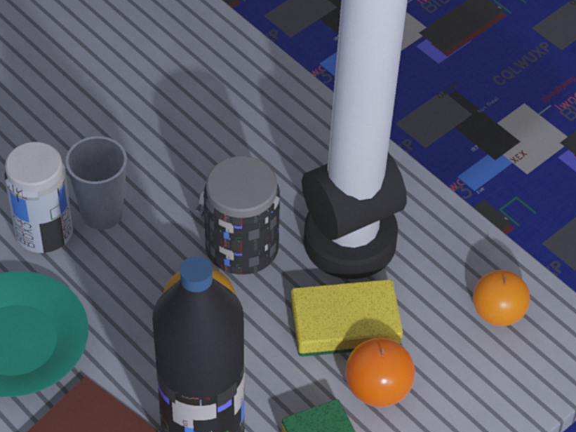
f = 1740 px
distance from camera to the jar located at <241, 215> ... 1.9 meters.
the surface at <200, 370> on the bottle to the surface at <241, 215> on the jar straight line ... 0.28 meters.
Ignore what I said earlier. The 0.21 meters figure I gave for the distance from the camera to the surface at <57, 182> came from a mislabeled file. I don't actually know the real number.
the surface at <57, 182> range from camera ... 1.92 meters.
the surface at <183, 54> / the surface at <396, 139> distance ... 1.05 meters.
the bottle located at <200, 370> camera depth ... 1.67 meters.
